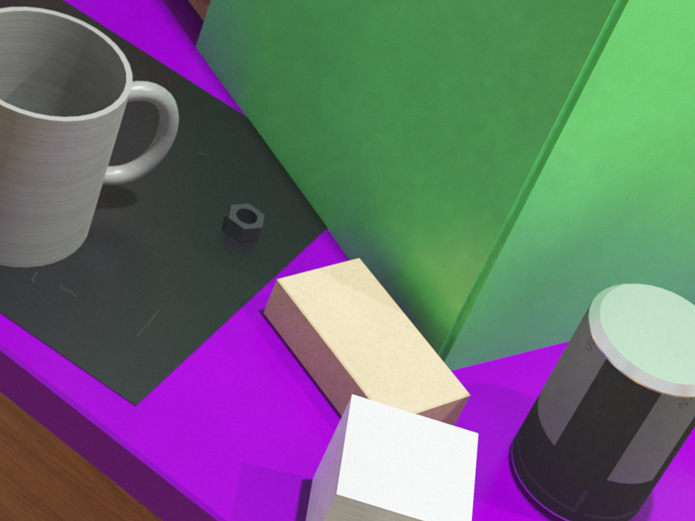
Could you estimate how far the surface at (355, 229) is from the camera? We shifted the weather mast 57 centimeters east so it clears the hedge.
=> Around 99.2 centimeters
